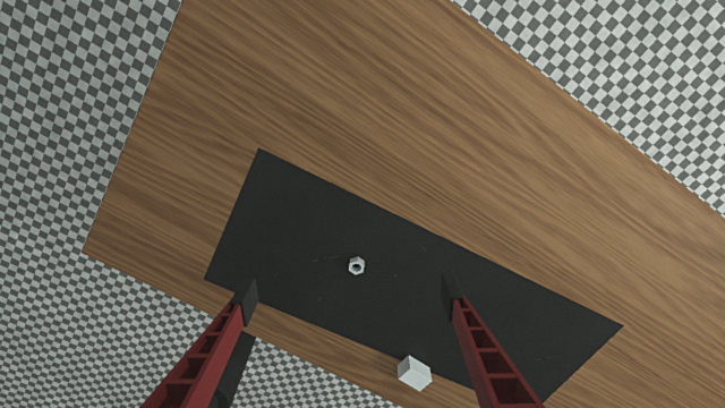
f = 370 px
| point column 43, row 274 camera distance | 1447 mm |
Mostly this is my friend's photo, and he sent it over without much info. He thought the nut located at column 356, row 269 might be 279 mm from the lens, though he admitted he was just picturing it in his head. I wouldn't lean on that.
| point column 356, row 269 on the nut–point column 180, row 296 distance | 254 mm |
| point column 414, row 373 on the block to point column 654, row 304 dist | 349 mm |
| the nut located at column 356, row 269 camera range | 499 mm |
